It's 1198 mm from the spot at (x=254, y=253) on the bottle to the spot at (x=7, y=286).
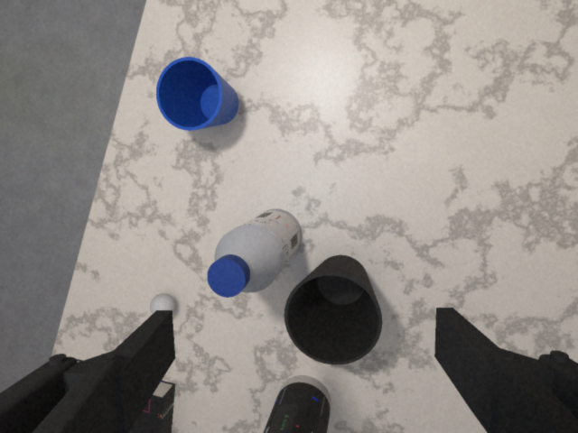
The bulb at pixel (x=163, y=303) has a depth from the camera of 401 mm.
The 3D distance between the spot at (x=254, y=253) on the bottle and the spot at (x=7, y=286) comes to 1198 mm.
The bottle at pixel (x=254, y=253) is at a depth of 273 mm.
